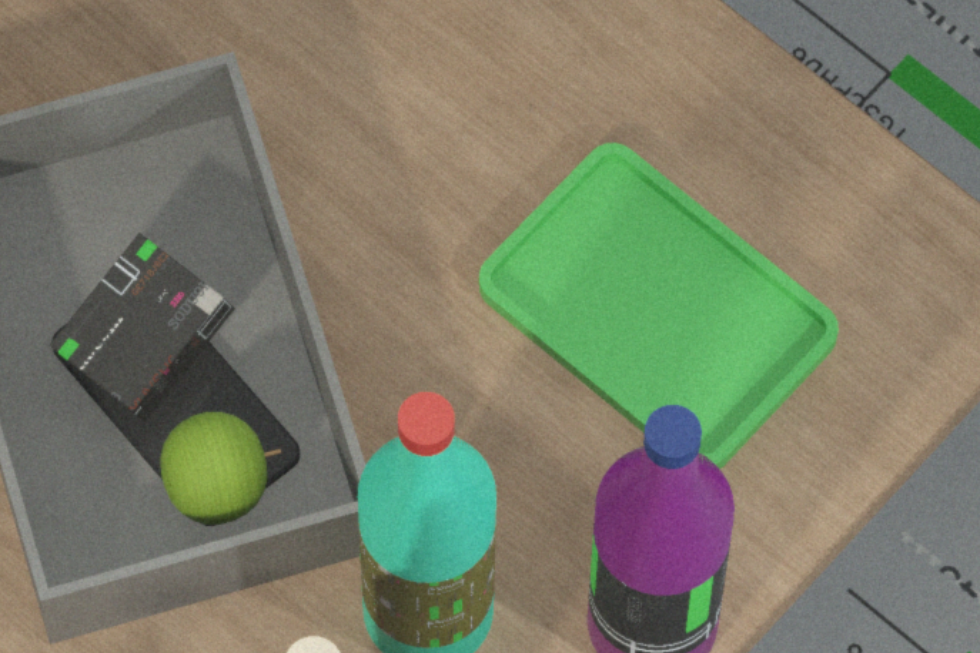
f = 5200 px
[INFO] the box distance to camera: 3.04 m
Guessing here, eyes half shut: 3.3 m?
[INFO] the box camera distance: 3.04 m
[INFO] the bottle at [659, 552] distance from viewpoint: 2.82 m
